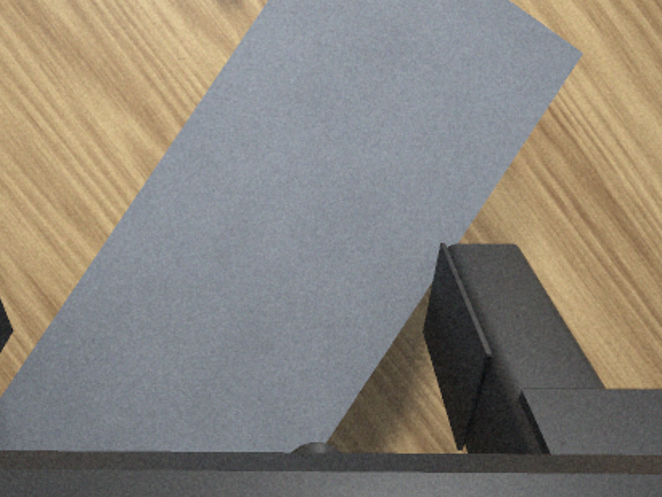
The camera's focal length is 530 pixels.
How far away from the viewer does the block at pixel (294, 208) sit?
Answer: Depth: 9.9 centimetres.
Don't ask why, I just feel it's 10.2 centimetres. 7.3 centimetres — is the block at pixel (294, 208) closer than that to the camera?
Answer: no
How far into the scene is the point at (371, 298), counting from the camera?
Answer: The depth is 10.3 centimetres.
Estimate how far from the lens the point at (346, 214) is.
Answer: The point at (346, 214) sits about 10.1 centimetres away.
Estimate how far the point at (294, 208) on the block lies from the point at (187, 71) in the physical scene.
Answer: Just about 6.1 centimetres.
